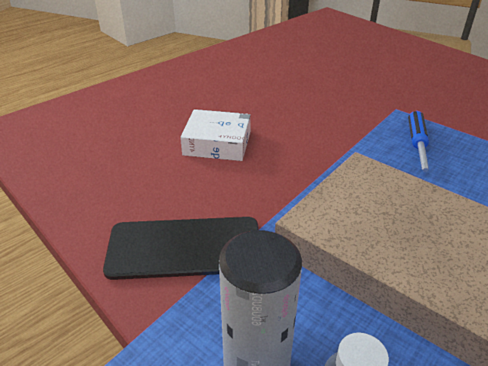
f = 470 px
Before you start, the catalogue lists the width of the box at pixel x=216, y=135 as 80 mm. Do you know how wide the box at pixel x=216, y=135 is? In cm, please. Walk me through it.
Actual span = 8.0 cm (your figure)
So the width is 8.0 cm.
